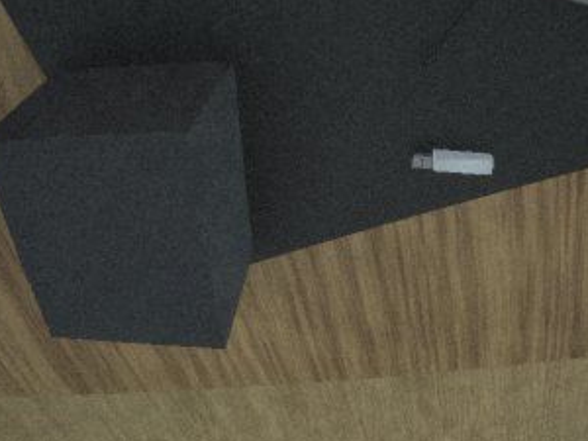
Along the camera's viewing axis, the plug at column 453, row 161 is 35.1 cm out.
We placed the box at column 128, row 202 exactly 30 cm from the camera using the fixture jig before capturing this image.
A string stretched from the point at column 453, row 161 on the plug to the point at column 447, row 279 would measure 10.2 cm.
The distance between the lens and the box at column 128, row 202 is 30 cm.
